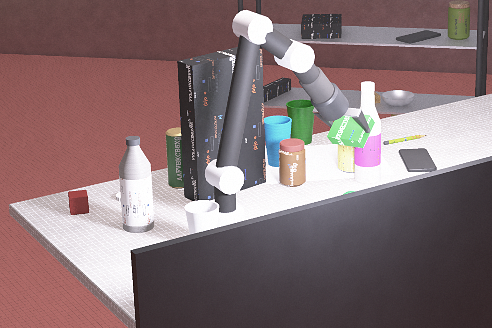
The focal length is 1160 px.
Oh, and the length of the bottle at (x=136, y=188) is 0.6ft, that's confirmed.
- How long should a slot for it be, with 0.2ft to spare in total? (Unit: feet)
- 0.8ft
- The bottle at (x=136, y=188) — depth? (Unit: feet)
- 6.9ft
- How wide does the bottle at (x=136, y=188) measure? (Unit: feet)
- 0.2ft
